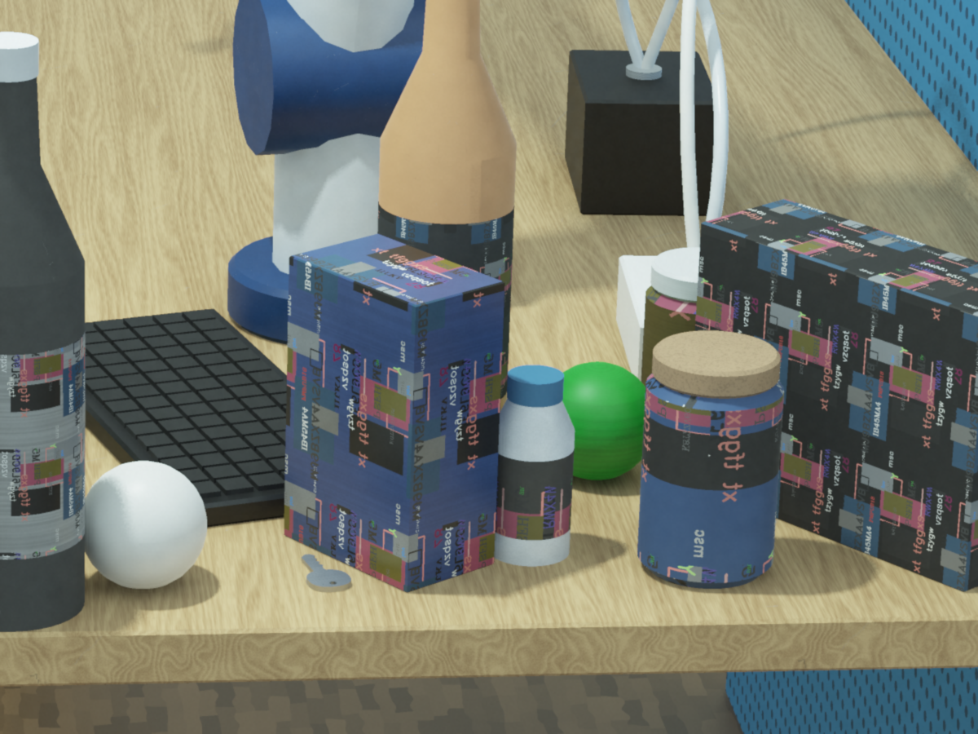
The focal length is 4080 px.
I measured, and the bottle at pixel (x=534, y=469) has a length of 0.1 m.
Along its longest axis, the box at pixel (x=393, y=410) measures 0.17 m.
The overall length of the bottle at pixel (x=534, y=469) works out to 0.1 m.
